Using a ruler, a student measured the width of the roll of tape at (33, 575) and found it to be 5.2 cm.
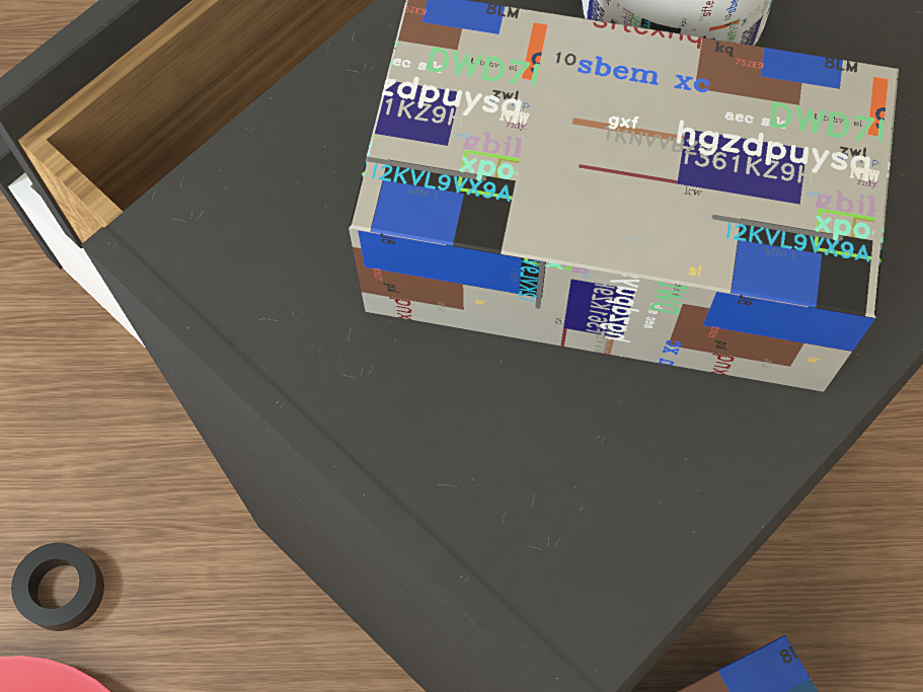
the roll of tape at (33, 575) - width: 5.2 cm
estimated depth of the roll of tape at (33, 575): 81.4 cm
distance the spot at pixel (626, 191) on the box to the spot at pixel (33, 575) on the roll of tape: 55.6 cm
